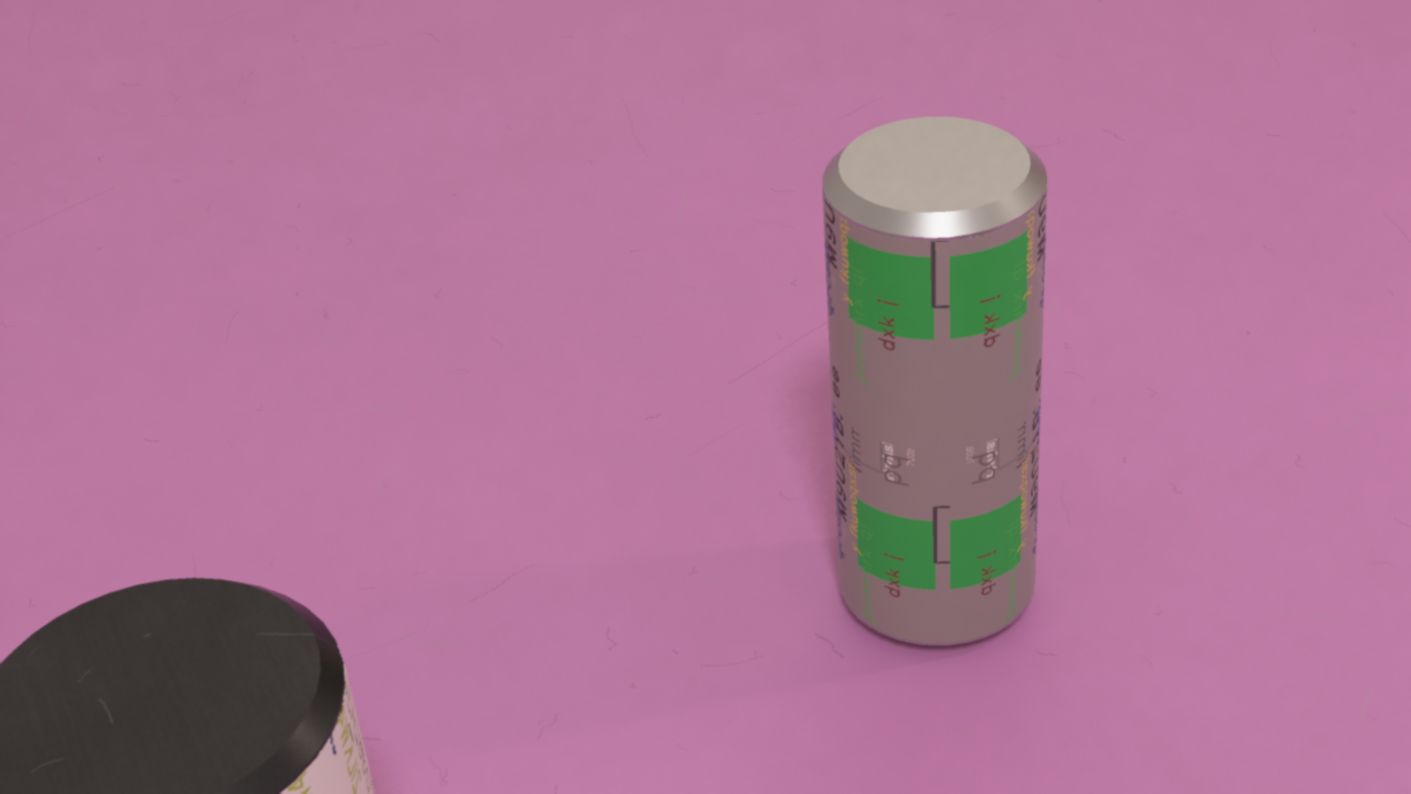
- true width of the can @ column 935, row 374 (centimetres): 5.2
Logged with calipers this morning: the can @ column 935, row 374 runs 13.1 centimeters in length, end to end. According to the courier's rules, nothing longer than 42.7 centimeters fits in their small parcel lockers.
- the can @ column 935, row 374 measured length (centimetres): 13.1
